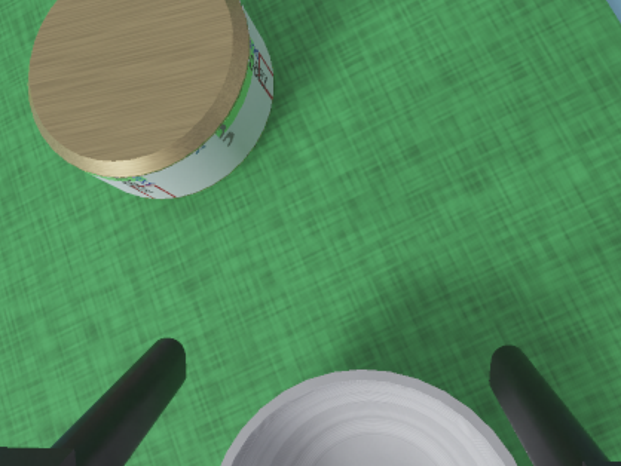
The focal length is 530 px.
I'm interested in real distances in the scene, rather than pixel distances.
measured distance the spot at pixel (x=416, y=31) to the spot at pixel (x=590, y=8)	2.5 inches
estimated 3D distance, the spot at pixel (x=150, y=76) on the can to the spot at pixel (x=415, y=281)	4.5 inches
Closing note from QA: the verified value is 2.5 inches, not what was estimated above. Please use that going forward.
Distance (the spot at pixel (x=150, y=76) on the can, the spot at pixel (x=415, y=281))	2.5 inches
